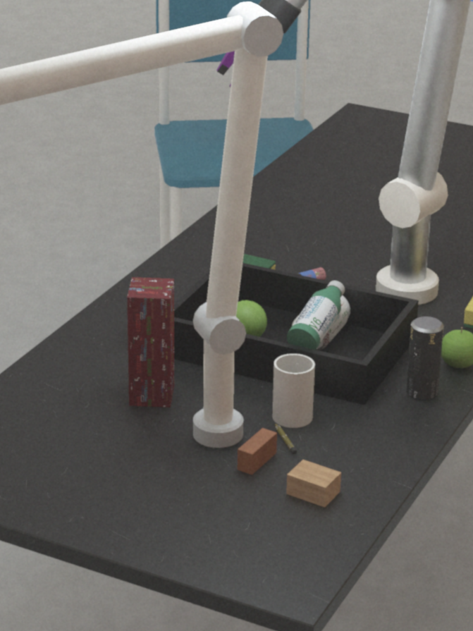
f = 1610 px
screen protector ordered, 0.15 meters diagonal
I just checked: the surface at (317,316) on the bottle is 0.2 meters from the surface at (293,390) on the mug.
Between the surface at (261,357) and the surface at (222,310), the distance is 0.3 meters.
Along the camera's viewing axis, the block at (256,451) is 2.6 meters out.
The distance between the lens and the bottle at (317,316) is 2.9 meters.
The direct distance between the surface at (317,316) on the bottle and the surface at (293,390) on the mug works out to 0.2 meters.
